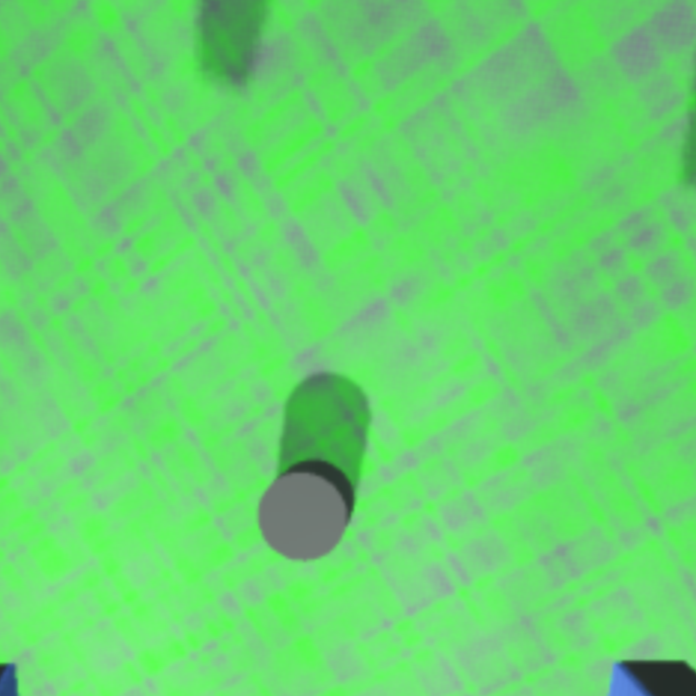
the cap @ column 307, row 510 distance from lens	7.5 in
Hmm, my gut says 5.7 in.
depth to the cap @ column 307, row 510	7.5 in
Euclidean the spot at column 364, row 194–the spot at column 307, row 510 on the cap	3.1 in
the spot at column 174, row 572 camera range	8.5 in
